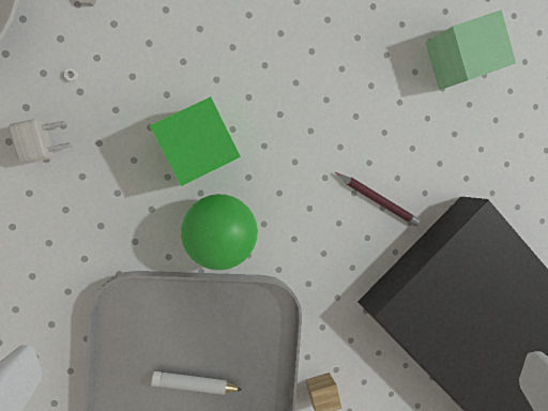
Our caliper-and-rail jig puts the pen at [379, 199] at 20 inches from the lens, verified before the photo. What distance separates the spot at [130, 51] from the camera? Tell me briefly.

The camera is separated from the spot at [130, 51] by 18.3 inches.

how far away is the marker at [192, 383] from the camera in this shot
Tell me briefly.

The depth of the marker at [192, 383] is 19 inches.

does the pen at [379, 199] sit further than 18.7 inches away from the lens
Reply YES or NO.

YES

